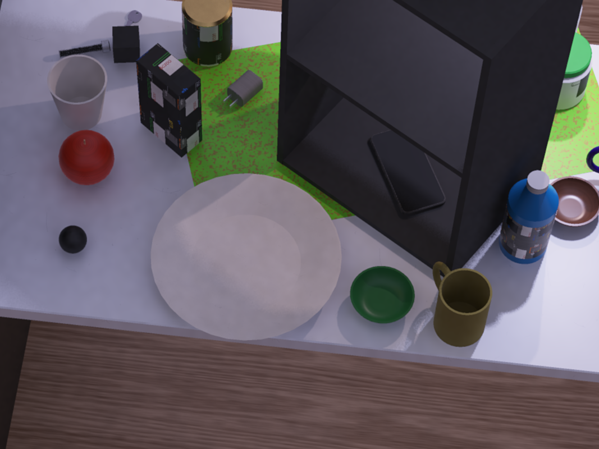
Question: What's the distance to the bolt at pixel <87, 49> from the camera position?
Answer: 3.06 metres

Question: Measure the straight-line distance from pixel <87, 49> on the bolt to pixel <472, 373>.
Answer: 1.04 metres

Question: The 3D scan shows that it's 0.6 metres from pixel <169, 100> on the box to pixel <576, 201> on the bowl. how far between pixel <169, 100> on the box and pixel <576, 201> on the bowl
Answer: 0.6 metres

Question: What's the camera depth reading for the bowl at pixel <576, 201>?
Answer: 2.94 metres

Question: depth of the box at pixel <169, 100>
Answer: 2.86 metres

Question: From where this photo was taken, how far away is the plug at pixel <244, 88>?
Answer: 3 metres

